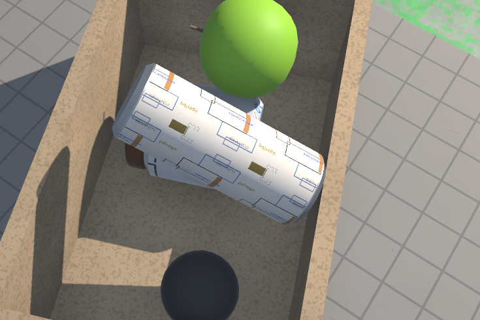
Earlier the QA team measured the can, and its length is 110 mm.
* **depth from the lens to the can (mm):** 341
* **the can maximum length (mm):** 110
